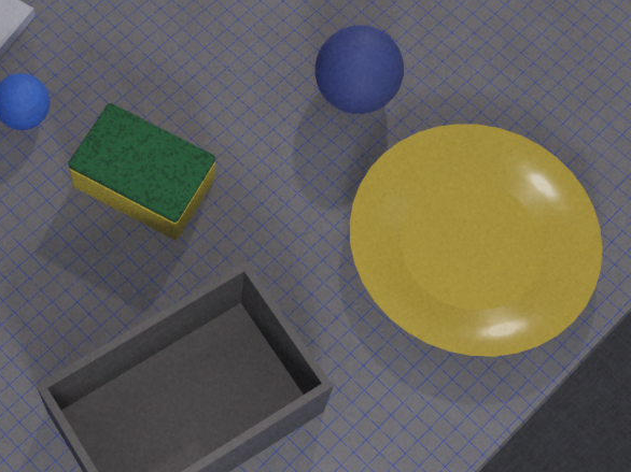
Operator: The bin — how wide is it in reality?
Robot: 116 millimetres.
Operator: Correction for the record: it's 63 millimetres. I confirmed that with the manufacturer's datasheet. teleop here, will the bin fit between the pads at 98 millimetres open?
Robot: Yes.
